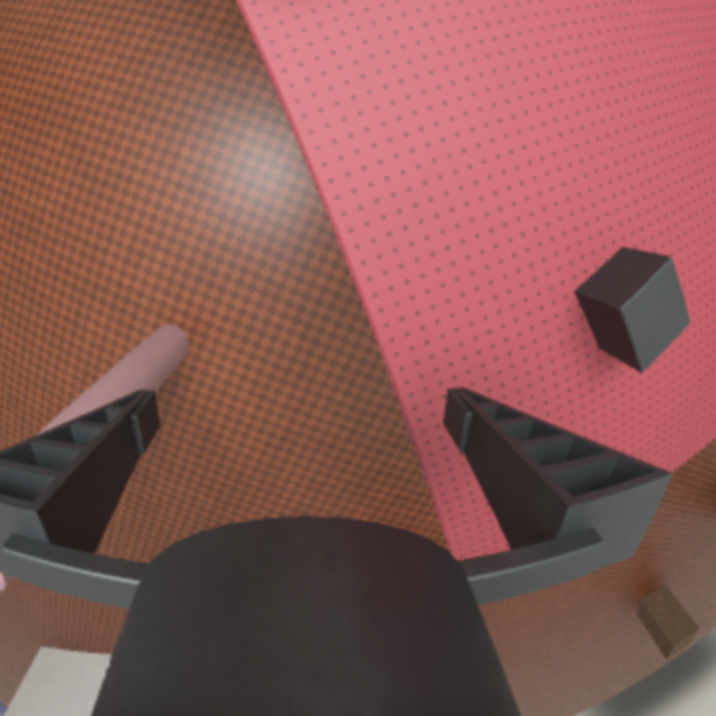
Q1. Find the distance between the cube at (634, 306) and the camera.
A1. About 18.6 centimeters

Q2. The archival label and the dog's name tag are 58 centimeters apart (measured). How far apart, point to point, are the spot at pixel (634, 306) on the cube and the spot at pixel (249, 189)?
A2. About 80.1 centimeters

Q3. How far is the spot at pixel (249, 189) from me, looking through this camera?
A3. About 81.3 centimeters

